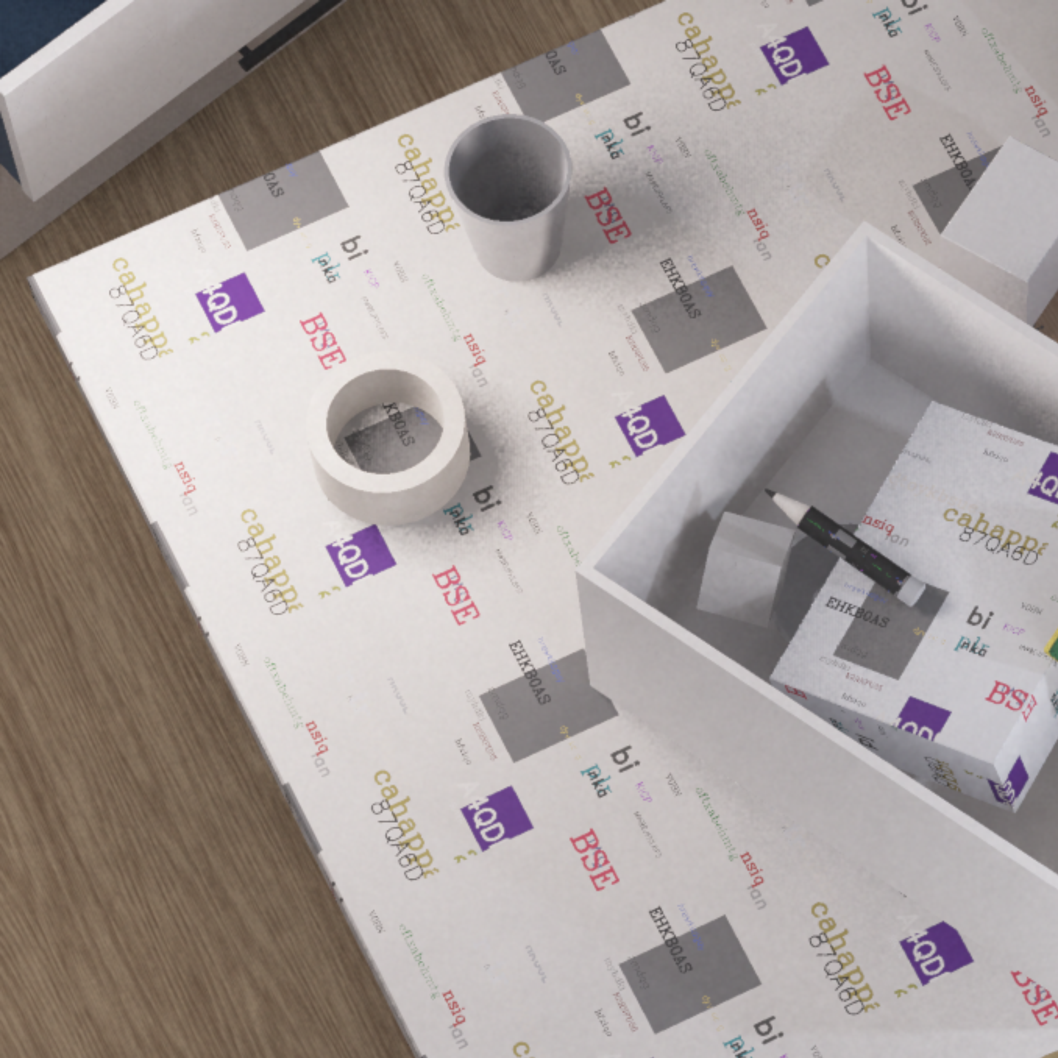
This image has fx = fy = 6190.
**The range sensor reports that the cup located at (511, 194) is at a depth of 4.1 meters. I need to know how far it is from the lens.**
4.1 meters from the camera.

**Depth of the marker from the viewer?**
The depth is 3.9 meters.

